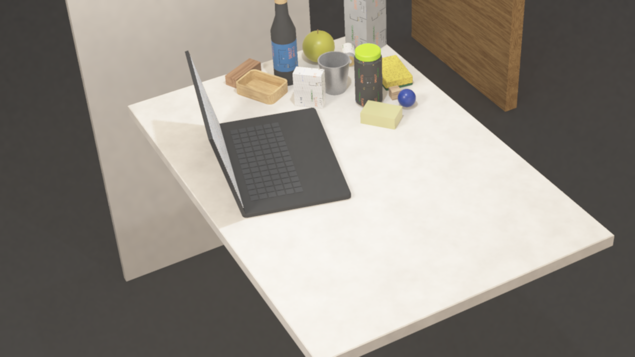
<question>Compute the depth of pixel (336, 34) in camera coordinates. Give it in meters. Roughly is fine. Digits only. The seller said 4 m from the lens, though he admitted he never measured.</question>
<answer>4.5</answer>
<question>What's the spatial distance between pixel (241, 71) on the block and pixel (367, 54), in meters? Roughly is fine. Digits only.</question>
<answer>0.3</answer>
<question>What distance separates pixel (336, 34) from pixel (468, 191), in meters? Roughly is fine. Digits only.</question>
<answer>2.3</answer>
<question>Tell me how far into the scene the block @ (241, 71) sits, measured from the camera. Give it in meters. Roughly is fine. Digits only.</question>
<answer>2.6</answer>
